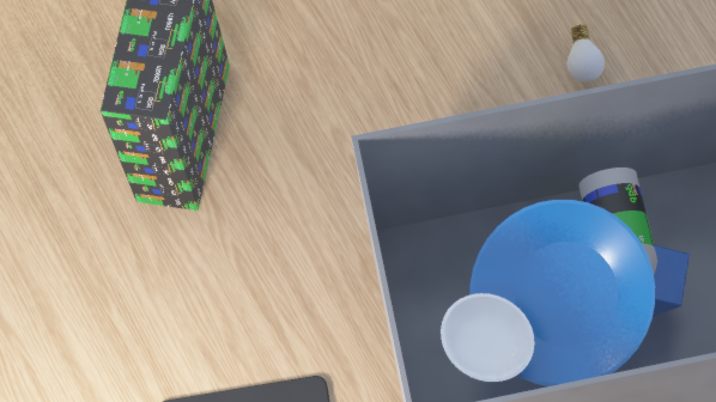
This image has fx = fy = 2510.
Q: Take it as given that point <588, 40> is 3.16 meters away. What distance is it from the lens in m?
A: 3.16 m.
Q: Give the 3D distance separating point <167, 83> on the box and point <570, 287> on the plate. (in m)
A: 0.52 m.
